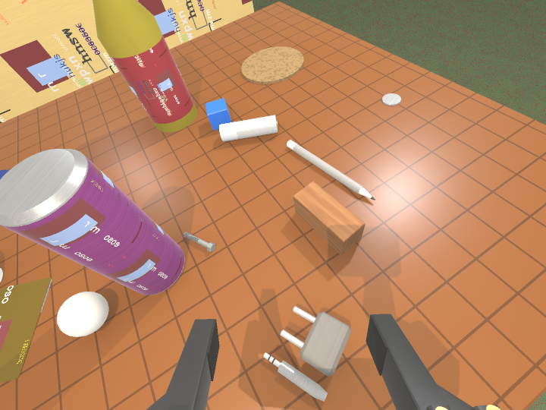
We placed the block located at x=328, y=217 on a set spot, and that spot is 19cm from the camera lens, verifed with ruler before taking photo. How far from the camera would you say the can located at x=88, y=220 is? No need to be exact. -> The depth is 13cm.
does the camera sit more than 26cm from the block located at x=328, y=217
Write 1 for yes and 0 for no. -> 0
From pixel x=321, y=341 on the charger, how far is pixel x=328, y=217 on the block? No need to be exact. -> Straight line: 8cm.
